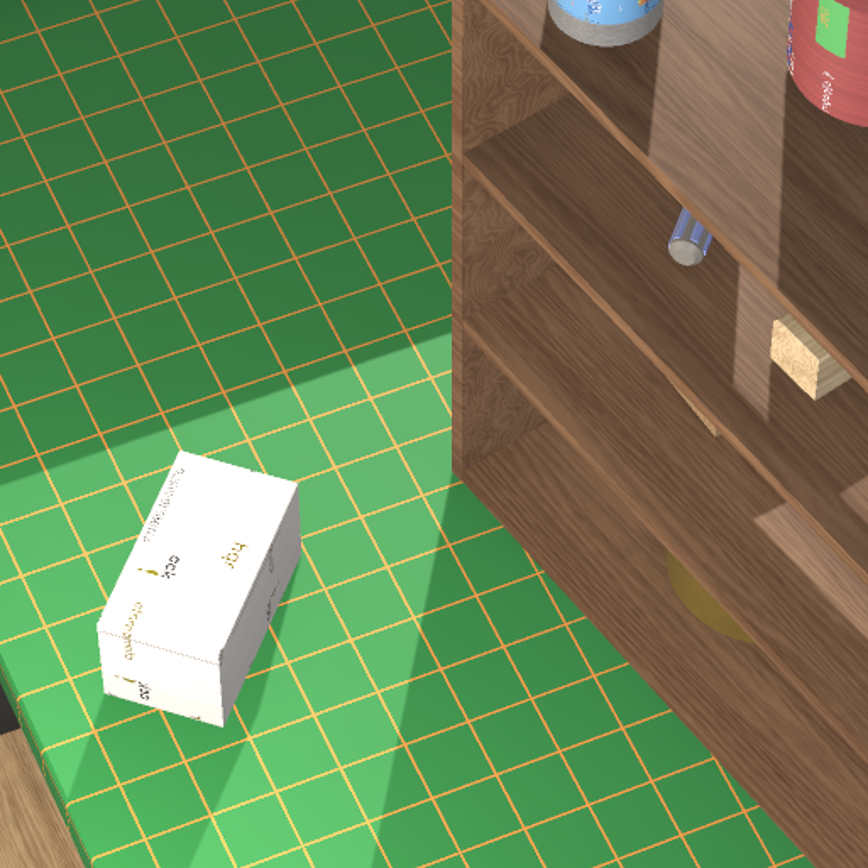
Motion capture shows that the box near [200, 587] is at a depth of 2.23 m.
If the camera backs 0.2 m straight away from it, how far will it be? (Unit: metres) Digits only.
2.43
